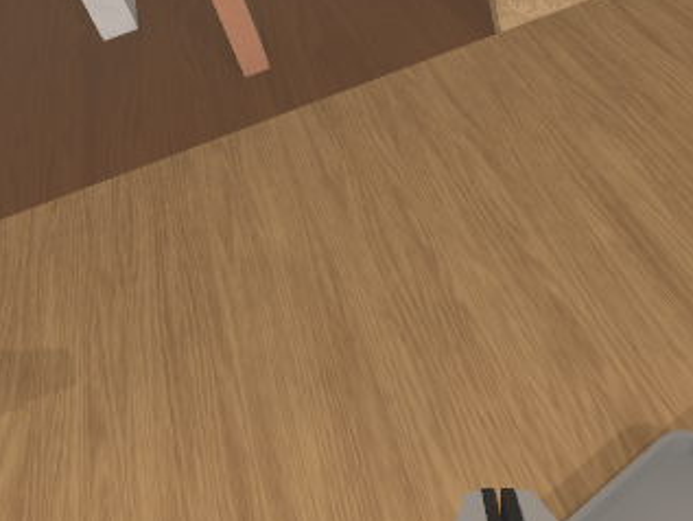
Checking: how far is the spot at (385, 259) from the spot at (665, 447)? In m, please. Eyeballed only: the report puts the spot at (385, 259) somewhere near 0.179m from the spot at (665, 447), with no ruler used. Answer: 0.219m
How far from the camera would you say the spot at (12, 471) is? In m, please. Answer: 0.508m
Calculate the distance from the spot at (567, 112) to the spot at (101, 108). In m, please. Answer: 1.842m
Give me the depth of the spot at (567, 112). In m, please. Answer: 0.599m
